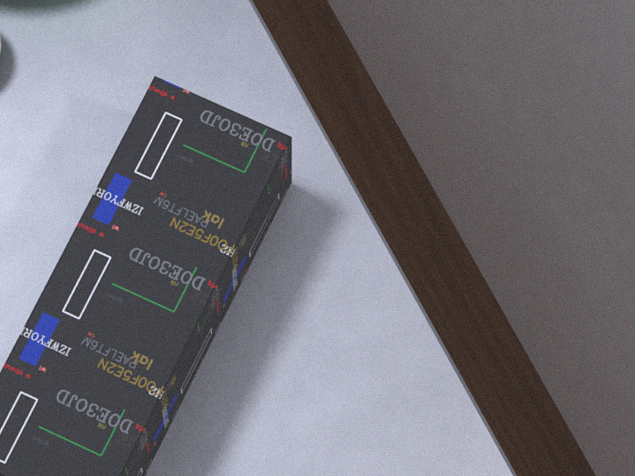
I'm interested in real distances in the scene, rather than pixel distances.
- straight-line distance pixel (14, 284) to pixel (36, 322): 0.08m
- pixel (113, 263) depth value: 1.32m
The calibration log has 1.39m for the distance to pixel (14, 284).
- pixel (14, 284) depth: 1.39m
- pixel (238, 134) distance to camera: 1.34m
